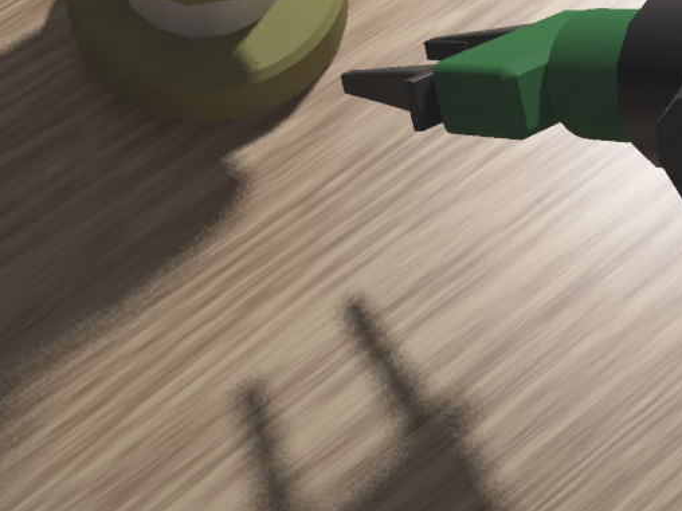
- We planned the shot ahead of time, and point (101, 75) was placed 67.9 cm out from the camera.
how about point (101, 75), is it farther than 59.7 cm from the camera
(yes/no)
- yes
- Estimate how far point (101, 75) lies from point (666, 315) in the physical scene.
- 24.5 cm
